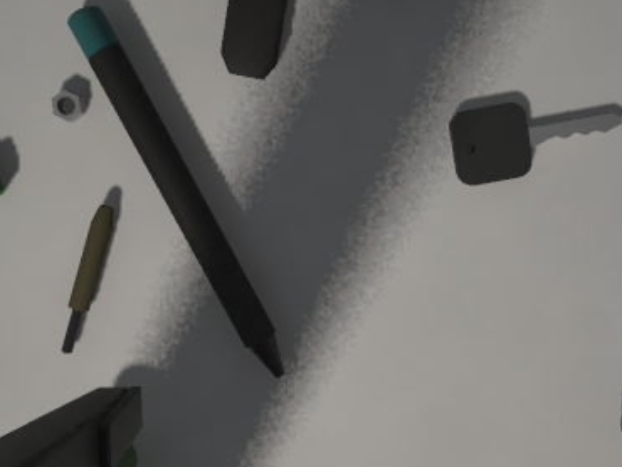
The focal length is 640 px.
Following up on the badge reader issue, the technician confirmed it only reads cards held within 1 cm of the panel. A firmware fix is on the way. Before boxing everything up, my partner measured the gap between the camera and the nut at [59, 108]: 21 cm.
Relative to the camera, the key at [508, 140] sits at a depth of 21 cm.
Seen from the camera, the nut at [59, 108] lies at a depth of 21 cm.
